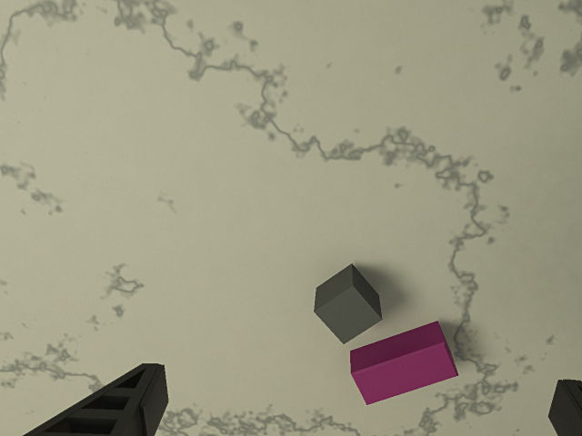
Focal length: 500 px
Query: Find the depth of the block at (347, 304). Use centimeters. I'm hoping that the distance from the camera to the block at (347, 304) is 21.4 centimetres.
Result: 25.5
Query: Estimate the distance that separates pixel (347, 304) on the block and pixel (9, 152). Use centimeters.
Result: 19.2
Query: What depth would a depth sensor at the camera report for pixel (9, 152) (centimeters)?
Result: 27
